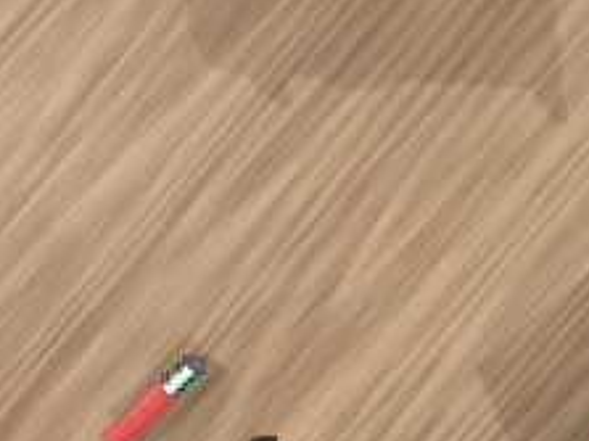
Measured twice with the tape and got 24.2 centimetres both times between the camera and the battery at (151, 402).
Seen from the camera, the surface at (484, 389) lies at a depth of 20.7 centimetres.
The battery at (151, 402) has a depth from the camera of 24.2 centimetres.
